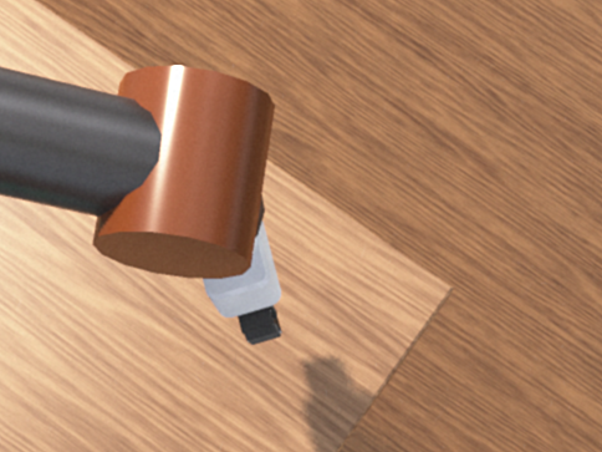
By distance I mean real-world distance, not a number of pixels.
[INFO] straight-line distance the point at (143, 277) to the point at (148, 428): 13 cm
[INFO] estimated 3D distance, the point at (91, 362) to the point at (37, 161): 45 cm
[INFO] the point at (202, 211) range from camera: 155 cm
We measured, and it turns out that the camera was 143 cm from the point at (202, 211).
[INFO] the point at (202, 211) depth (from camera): 143 cm
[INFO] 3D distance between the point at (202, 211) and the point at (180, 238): 2 cm
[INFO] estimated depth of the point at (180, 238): 143 cm
